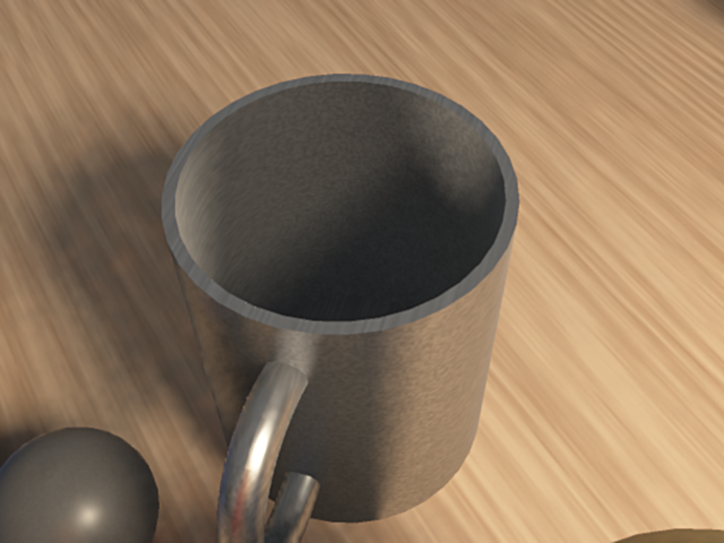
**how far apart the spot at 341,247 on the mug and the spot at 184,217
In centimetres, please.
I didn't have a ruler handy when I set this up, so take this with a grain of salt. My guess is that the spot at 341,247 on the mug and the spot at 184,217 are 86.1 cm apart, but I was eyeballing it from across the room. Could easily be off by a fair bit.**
7.4

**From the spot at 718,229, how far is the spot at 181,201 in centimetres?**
20.1

